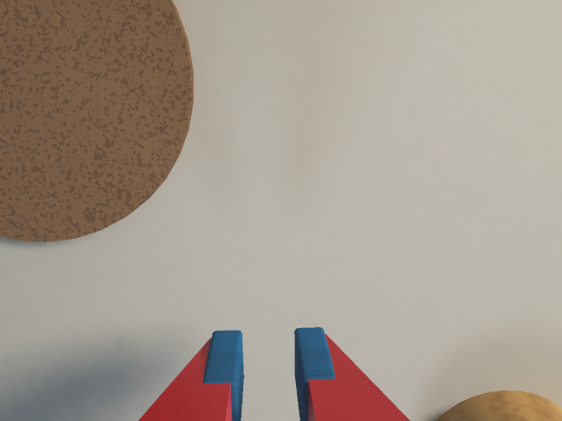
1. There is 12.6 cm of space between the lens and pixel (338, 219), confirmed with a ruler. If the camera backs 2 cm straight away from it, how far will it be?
14.6 cm
